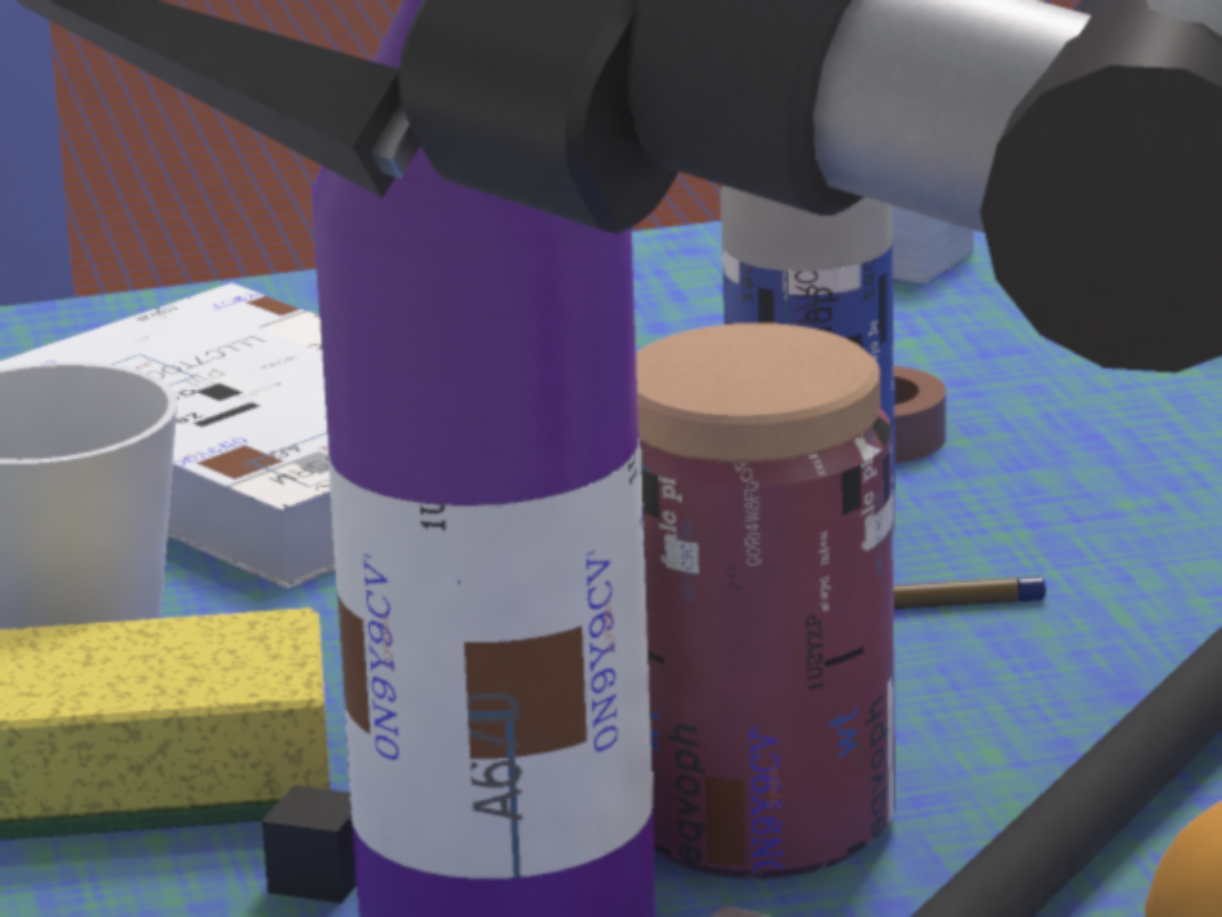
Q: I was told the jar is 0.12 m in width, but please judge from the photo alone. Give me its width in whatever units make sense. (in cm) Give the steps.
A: Depth ≈ 127.7 cm
Edges: (647, 604), (893, 596)
Size in pixels = √((893 − 647)² + (604 − 596)²) = 246 px
Focal length ≈ 4310 px
Real size = depth × size in pixels / focal length = 127.7 × 246 / 4310 = 7.3 cm
